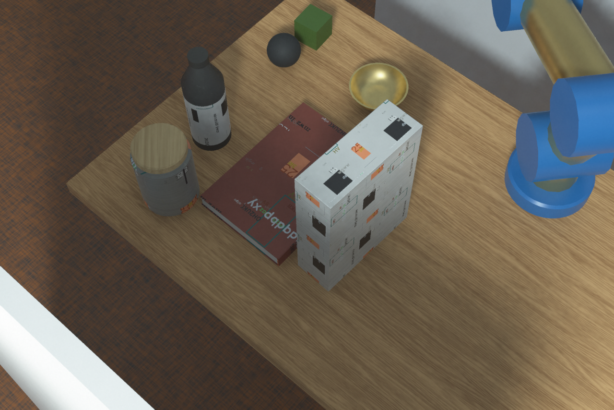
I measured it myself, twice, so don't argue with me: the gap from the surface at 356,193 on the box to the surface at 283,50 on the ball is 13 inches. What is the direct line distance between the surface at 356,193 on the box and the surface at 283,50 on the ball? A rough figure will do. 13 inches.
